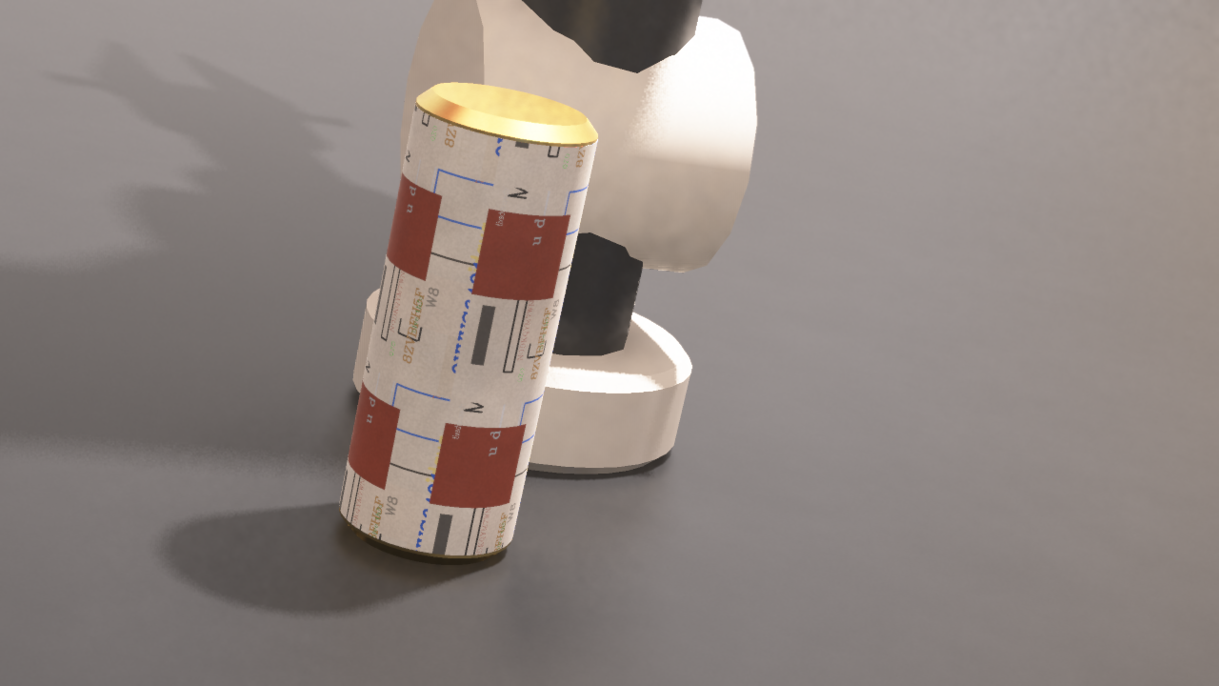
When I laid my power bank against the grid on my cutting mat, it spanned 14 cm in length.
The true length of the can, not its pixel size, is 13.9 cm.
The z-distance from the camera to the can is 62.8 cm.
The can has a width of 5.2 cm.
